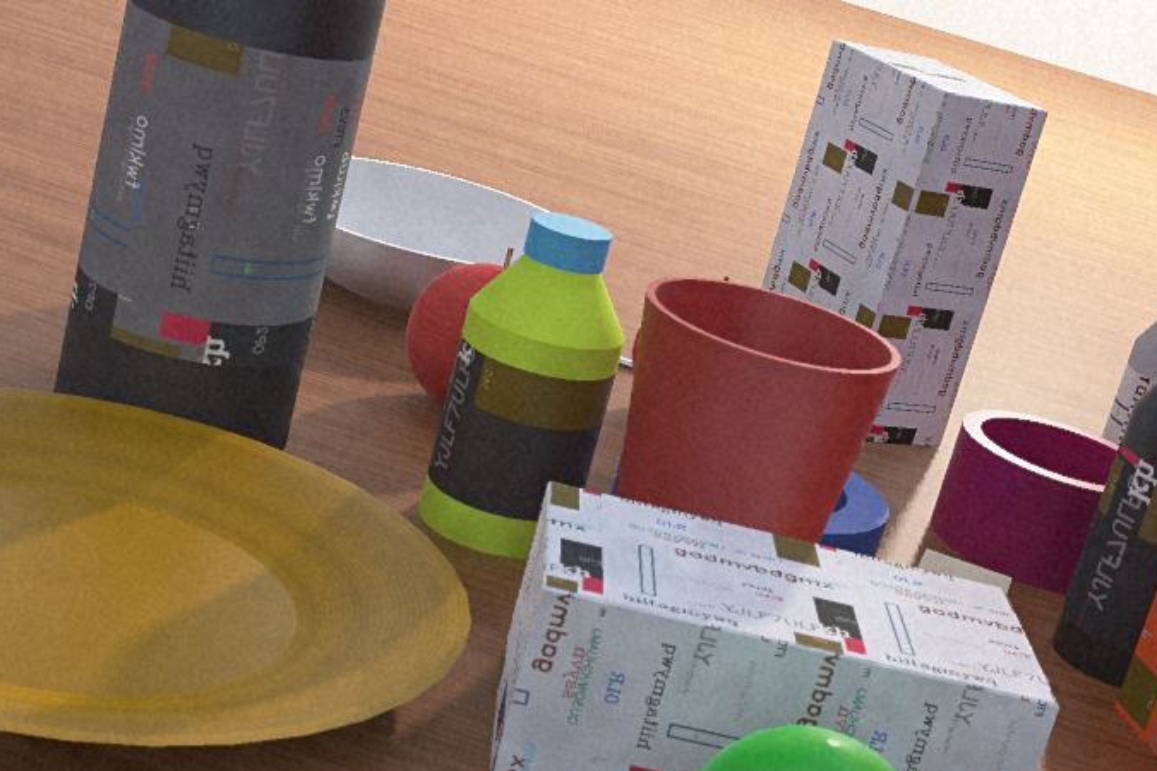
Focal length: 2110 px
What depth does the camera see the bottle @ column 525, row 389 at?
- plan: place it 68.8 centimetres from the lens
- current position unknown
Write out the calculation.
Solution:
Physical size ~ 5.6 cm
Opposite edges: (455, 365), (606, 403)
Apparent size = sqrt((606 - 455)**2 + (403 - 365)**2) = 156 px
Depth = focal length * physical size / apparent size = 2110 * 5.6 / 156 = 75.7 cm
